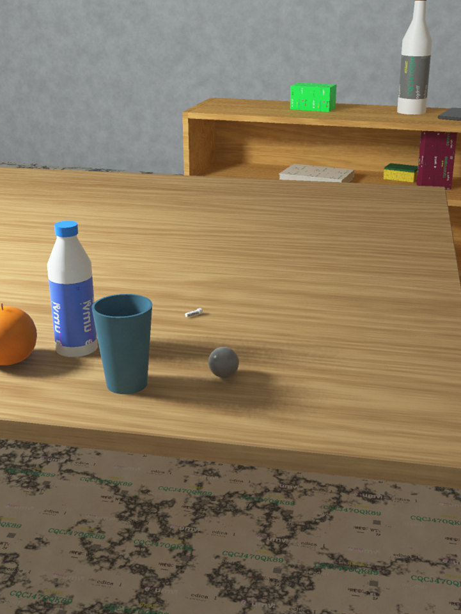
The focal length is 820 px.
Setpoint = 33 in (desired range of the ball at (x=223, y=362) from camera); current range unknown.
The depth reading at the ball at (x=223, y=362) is 40.9 in.
